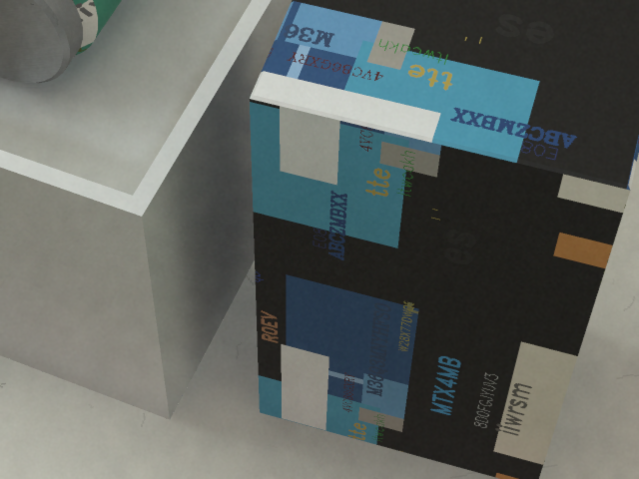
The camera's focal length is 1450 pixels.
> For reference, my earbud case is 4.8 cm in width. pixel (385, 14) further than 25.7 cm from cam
Yes
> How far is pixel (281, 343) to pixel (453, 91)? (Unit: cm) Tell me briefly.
A string stretched from pixel (281, 343) to pixel (453, 91) would measure 12.6 cm.
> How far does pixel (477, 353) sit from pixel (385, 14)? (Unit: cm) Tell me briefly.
Going straight from pixel (385, 14) to pixel (477, 353) covers 11 cm.
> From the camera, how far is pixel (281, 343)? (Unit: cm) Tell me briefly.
The z-distance from the camera to pixel (281, 343) is 46.7 cm.
